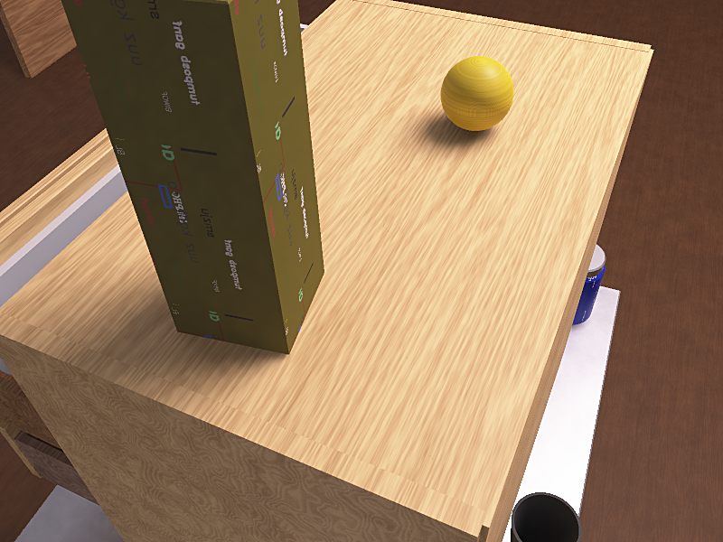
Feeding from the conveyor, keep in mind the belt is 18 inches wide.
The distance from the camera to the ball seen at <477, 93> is 20 inches.
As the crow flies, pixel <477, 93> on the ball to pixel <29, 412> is 17.7 inches.
